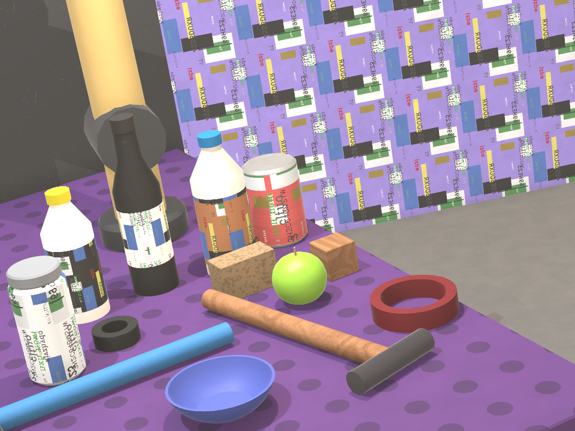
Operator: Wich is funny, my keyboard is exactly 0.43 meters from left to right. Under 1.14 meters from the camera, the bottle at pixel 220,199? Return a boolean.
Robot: False
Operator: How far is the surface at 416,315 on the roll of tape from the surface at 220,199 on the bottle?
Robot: Roughly 0.32 meters.
